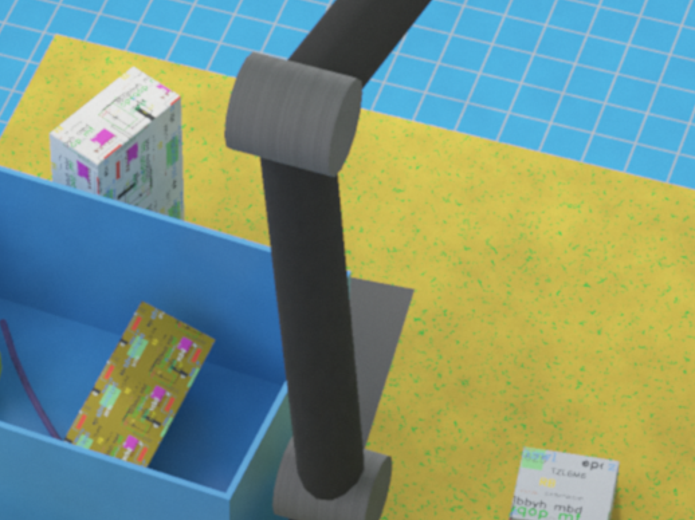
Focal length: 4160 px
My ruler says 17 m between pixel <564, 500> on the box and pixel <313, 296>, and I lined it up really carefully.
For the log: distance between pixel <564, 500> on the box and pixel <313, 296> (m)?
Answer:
Roughly 0.54 m. The 17 m figure must have the wrong number or unit.
